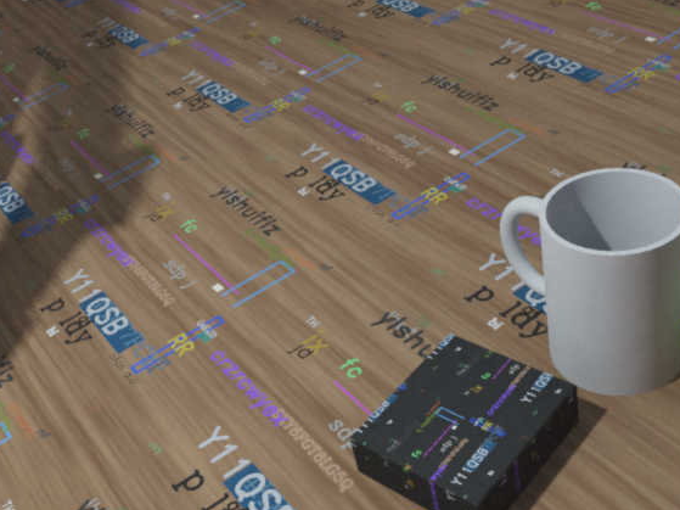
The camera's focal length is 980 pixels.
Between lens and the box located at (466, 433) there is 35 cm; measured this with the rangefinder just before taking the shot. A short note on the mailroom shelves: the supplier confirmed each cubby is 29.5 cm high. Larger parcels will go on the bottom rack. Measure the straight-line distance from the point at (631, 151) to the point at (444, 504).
23.8 cm
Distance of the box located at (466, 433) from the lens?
That's 35 cm.
